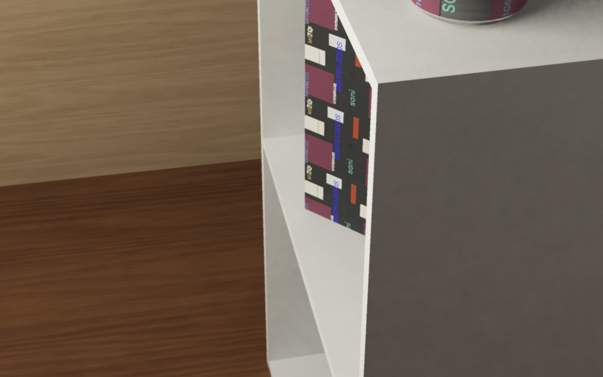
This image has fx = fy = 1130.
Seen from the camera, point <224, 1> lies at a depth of 133.3cm.
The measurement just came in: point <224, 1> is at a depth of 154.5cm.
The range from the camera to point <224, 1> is 154.5cm.
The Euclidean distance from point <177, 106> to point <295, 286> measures 43.7cm.
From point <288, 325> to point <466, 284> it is 60.6cm.
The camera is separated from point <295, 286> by 130.5cm.
